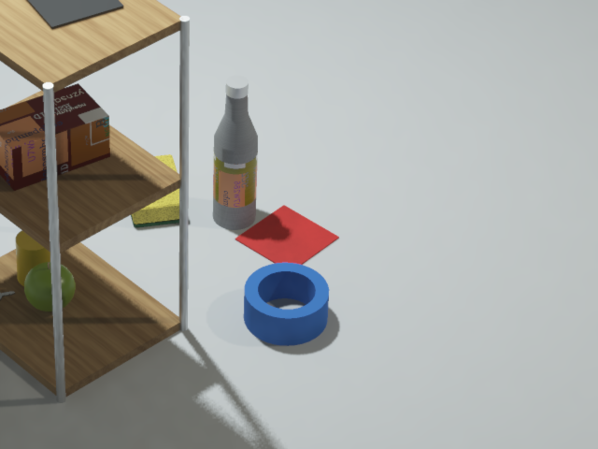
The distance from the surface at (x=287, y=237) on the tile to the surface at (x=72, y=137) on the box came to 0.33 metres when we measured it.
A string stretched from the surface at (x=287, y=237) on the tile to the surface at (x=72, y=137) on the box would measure 0.33 metres.
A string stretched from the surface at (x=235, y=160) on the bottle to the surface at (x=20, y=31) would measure 0.38 metres.
